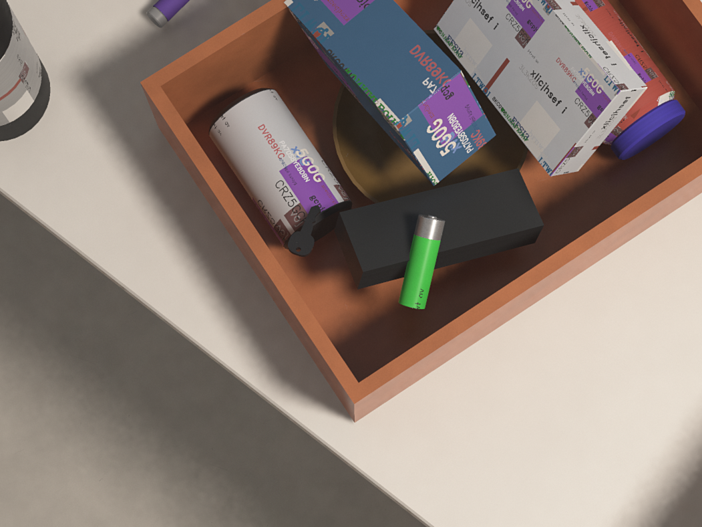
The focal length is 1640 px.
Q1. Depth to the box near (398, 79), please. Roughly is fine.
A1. 121 cm

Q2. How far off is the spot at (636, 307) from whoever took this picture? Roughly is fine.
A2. 135 cm

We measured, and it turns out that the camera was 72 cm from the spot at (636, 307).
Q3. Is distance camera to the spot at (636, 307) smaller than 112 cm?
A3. Yes

